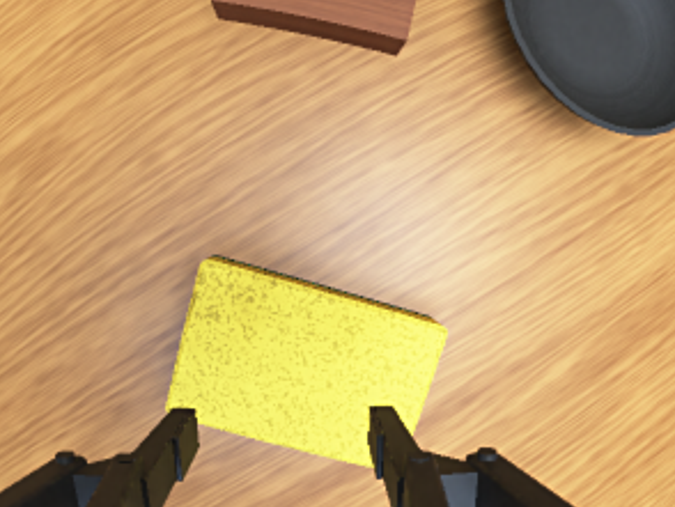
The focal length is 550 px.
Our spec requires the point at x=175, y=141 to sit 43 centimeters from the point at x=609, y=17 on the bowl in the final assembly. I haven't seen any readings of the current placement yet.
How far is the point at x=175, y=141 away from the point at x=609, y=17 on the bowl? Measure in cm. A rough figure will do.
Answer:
approx. 21 centimeters
